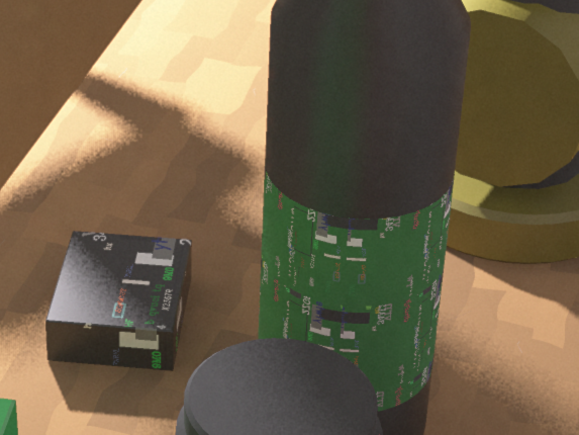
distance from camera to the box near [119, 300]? 911 millimeters.
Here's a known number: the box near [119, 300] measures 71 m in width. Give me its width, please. 71 m can't be right. It looks like about 71 millimeters.
